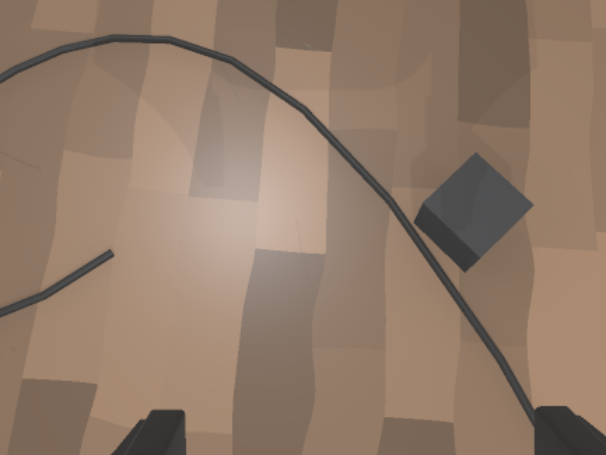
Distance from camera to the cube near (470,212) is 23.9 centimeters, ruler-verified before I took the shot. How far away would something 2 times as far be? 47.8 centimeters.
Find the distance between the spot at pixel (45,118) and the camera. 28.7 centimeters.
